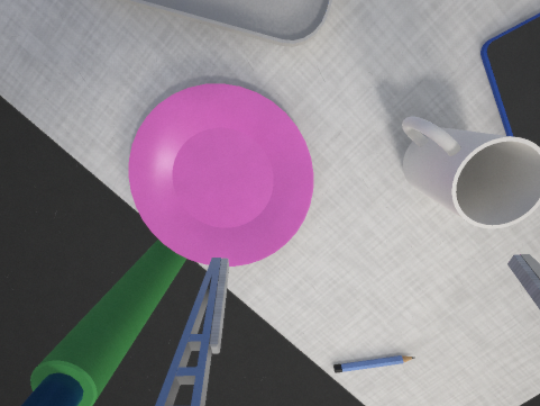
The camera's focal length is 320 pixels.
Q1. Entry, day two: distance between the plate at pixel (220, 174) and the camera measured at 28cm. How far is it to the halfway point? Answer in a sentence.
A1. Going by the figure you gave, it's 14cm.

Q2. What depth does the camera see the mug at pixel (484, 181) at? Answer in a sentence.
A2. The depth at the mug at pixel (484, 181) is 24.5cm.

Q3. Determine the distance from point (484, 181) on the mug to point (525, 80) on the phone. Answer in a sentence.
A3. In the real scene, point (484, 181) on the mug and point (525, 80) on the phone are separated by 8.3cm, point to point.

